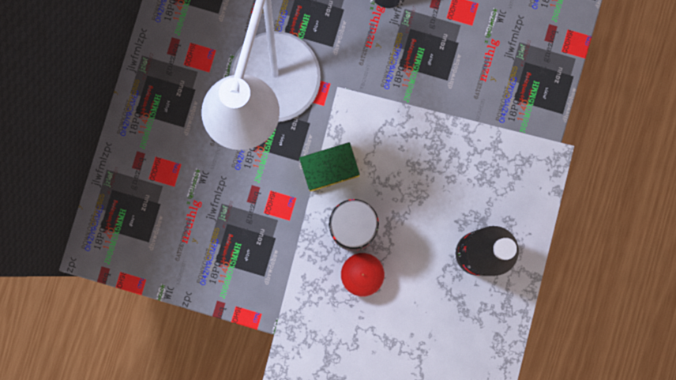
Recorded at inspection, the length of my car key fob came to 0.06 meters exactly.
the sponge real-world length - 0.09 meters
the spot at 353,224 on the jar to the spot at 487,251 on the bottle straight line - 0.22 meters
